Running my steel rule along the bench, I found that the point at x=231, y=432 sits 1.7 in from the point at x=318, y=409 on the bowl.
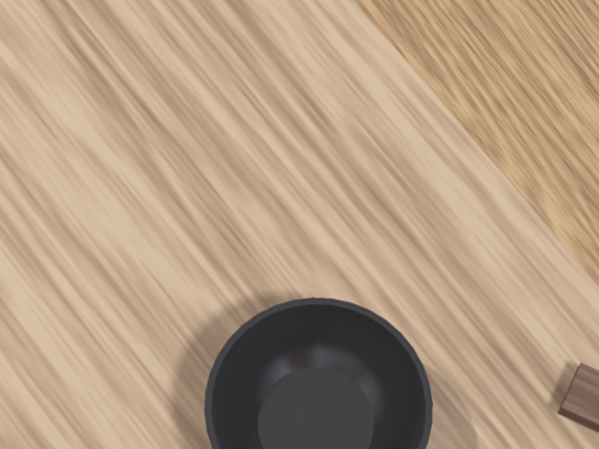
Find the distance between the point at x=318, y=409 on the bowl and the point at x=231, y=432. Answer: 1.7 in
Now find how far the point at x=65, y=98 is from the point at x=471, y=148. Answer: It comes to 7.7 in.
